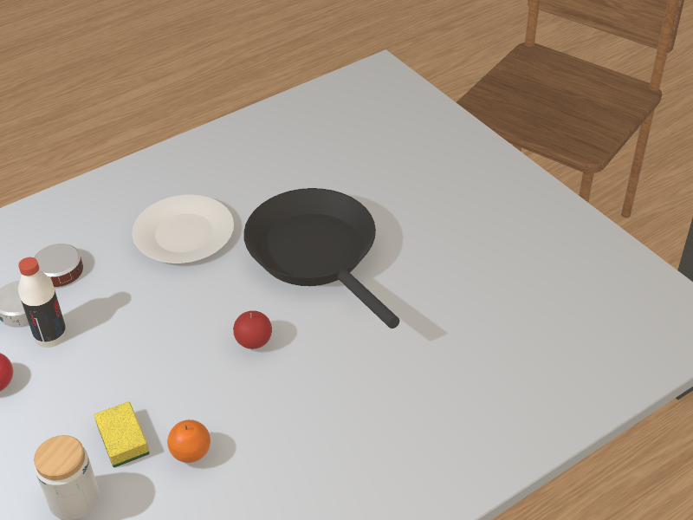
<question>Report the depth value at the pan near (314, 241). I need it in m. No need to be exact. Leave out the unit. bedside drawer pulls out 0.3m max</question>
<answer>2</answer>
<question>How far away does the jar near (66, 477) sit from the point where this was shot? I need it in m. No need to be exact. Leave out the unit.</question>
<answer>1.5</answer>
